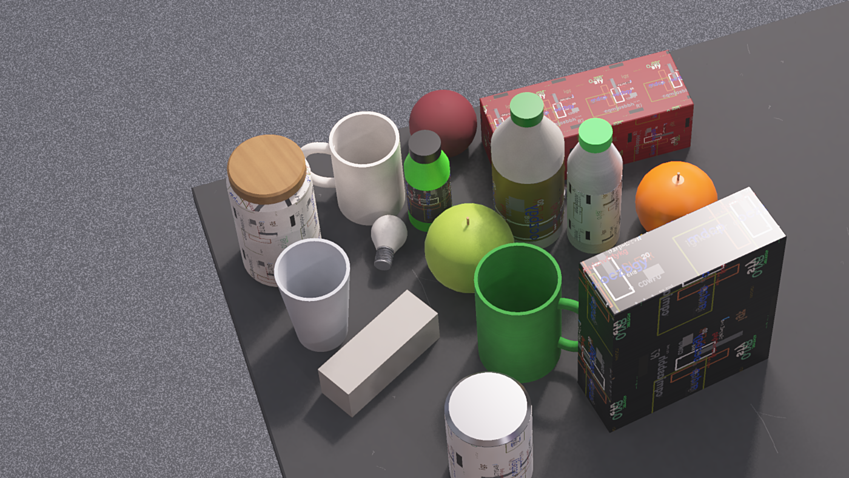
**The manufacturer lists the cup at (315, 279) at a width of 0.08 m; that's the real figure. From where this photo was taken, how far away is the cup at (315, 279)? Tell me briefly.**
That's 2.57 m.

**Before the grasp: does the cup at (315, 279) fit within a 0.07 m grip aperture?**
no

